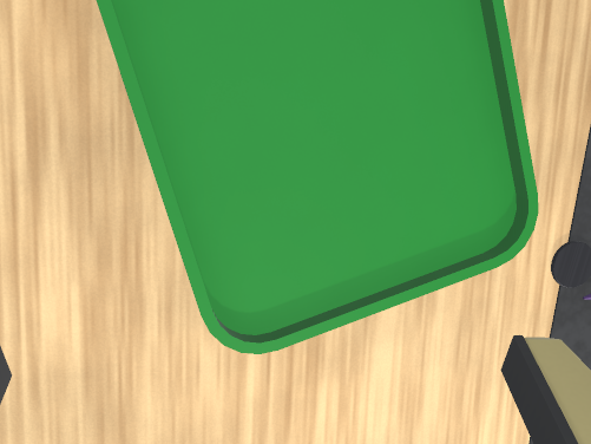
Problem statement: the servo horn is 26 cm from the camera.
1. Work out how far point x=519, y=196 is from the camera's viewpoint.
About 24.6 cm
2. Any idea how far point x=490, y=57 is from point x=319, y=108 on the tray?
About 7.3 cm
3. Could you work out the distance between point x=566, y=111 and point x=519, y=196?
About 4.2 cm
